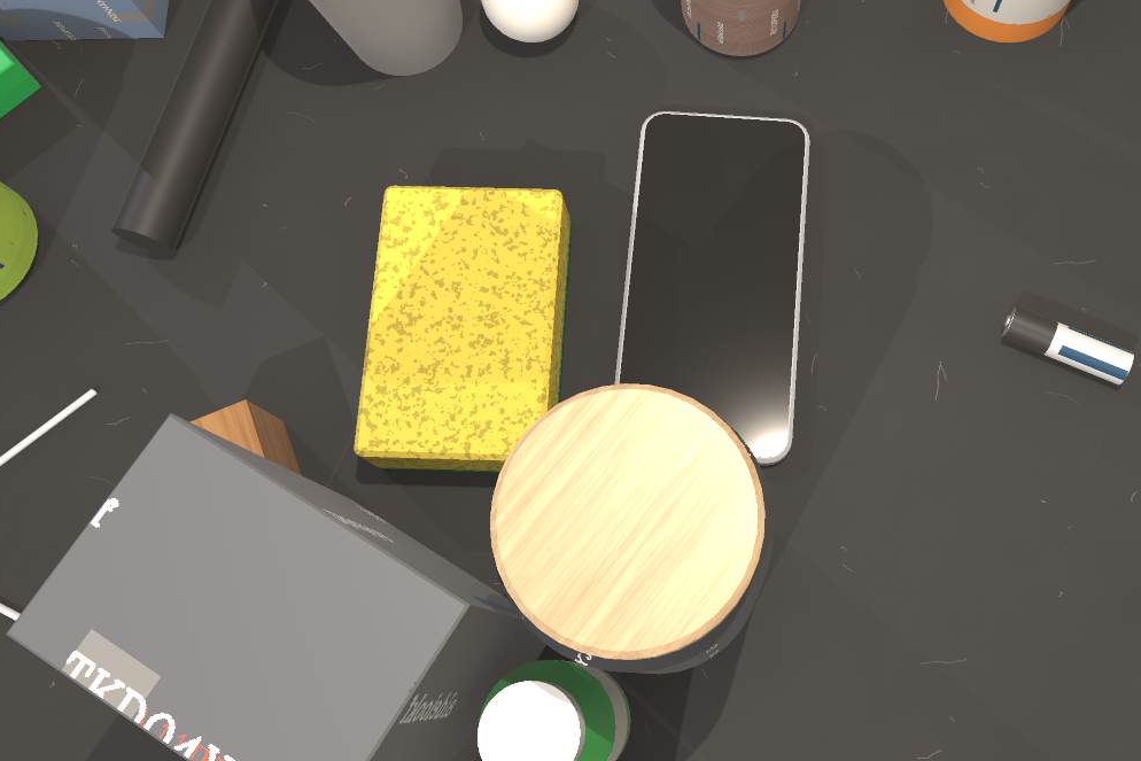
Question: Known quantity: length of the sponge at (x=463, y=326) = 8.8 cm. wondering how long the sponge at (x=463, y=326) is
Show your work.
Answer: Actual size = 8.8 cm (your figure)
Answer: 8.8 cm
